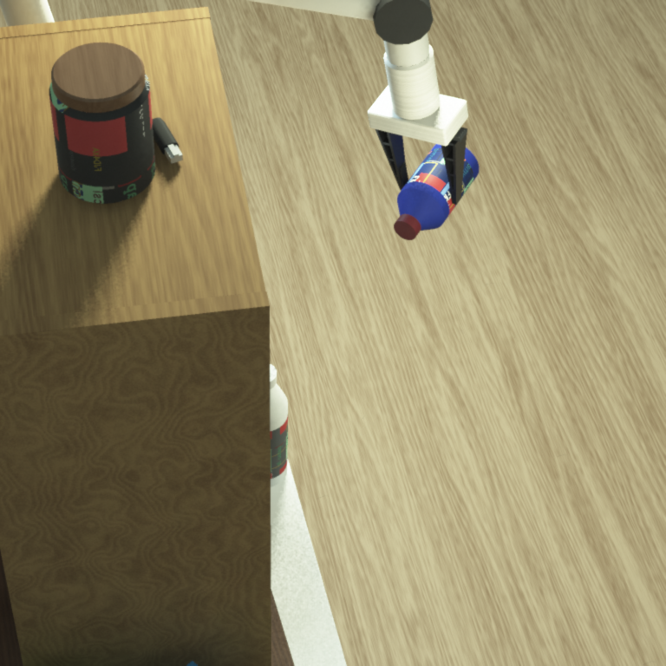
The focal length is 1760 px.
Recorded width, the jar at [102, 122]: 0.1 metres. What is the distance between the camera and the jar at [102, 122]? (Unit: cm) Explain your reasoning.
Real size ≈ 10.0 cm (as stated)
Edges: (53, 126), (151, 119)
Size in the image = √((151 - 53)² + (126 - 119)²) = 98 px
Depth = focal length · real size / size in the image = 1760 · 10.0 / 98 = 179.6 cm
